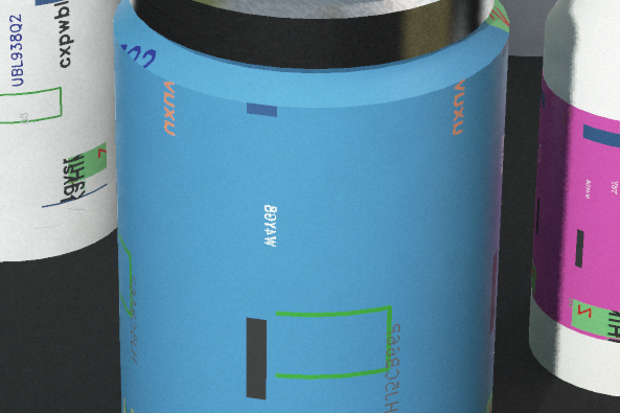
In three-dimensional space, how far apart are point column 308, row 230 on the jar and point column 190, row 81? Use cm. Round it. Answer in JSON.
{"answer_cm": 4}
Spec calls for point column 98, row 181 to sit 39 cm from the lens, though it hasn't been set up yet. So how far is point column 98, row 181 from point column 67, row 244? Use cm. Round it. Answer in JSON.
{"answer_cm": 2}
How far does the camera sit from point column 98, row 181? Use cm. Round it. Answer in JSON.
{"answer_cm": 81}
